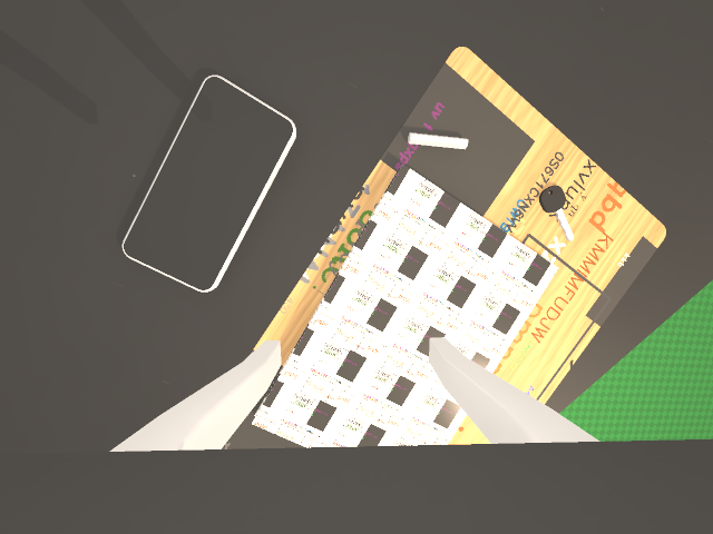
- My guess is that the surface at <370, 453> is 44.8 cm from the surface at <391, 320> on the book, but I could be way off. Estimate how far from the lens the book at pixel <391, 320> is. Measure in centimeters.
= 23.5
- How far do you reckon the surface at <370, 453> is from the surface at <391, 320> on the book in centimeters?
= 20.2
